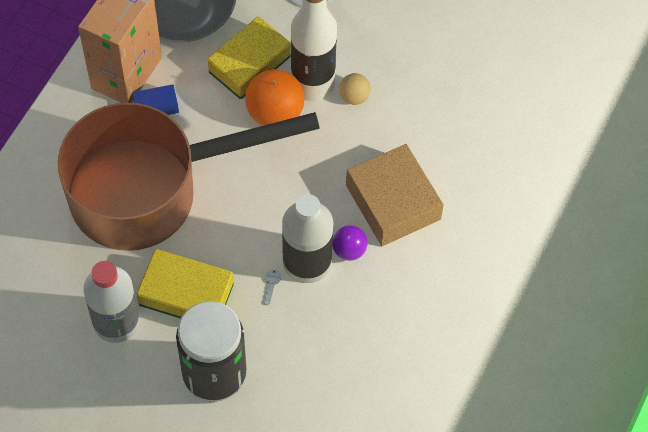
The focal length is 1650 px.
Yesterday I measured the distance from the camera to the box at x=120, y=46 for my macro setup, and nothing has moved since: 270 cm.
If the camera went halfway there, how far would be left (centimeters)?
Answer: 135 cm
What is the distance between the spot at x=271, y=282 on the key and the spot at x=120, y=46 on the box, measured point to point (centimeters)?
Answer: 46 cm
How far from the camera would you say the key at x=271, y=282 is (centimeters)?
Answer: 271 cm
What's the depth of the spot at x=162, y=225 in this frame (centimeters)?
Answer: 270 cm
